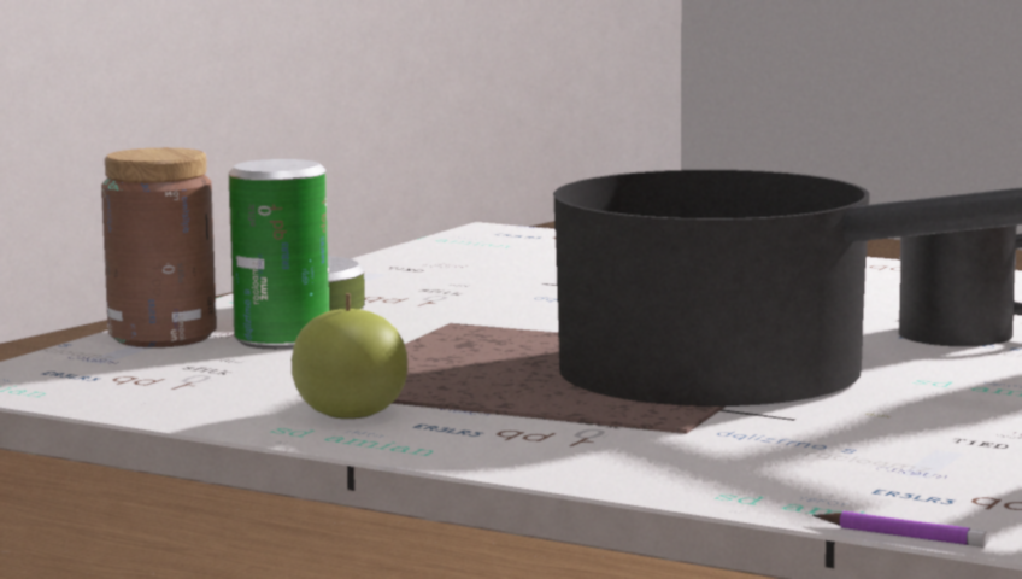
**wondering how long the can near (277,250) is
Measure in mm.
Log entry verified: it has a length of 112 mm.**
112 mm

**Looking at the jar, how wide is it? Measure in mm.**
~64 mm

